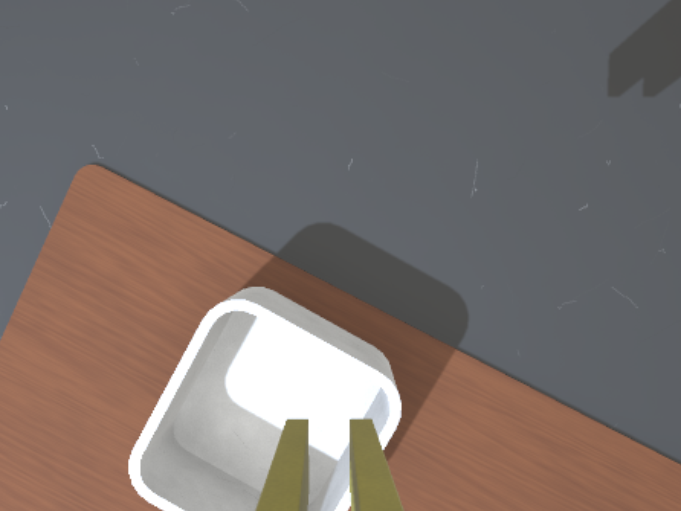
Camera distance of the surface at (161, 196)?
14.6 in.
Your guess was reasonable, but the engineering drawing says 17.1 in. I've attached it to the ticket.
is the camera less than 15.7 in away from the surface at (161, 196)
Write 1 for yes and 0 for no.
0
